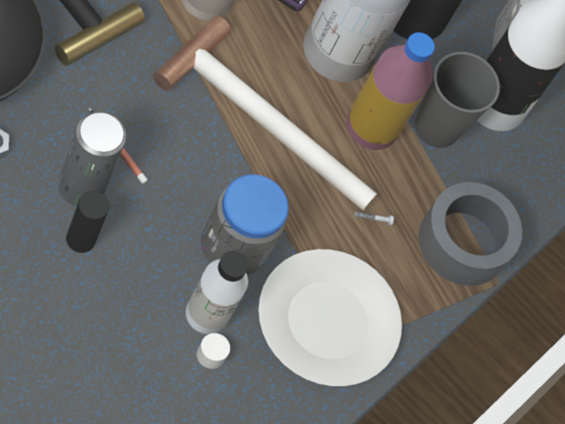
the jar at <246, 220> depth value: 2.27 meters.
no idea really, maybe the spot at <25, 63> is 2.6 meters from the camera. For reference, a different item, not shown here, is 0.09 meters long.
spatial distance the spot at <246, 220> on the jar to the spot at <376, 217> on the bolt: 0.21 meters.
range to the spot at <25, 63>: 2.38 meters.
